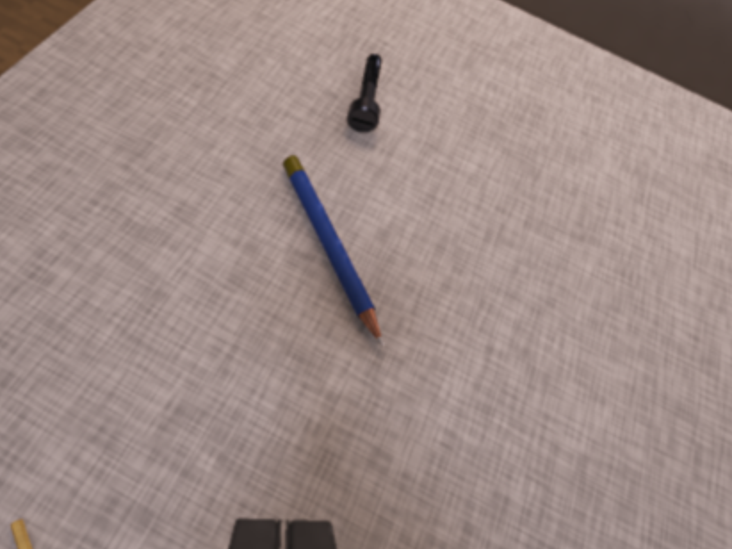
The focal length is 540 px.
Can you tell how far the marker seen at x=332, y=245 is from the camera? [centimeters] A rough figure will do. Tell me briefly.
Roughly 32 cm.

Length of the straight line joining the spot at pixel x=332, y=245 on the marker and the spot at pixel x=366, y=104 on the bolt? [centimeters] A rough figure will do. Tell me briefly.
Estimated: 11 cm.

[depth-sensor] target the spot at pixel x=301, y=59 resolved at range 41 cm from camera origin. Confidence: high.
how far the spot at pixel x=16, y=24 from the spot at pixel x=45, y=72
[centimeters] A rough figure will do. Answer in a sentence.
It comes to 109 cm.

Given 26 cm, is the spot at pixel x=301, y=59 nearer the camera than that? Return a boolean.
False

